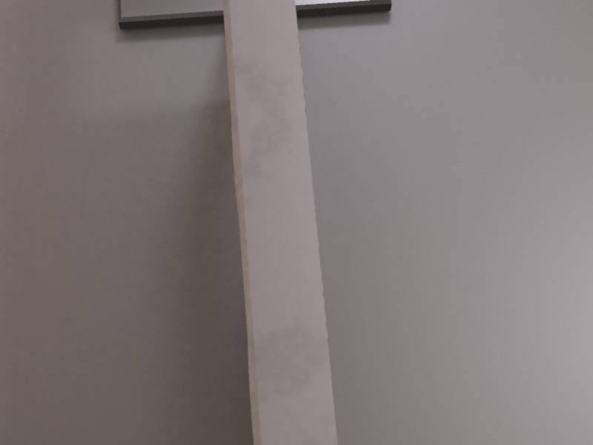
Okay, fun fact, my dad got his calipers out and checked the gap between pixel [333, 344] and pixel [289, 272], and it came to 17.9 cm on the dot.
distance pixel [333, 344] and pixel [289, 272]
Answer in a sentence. Going straight from pixel [333, 344] to pixel [289, 272] covers 17.9 cm.
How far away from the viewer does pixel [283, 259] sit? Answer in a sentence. Pixel [283, 259] sits 48.6 cm from the camera.
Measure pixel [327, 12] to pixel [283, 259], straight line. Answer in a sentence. The 3D distance between pixel [327, 12] and pixel [283, 259] comes to 27.9 cm.
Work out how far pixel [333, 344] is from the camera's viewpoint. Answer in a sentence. The distance between the lens and pixel [333, 344] is 65.6 cm.
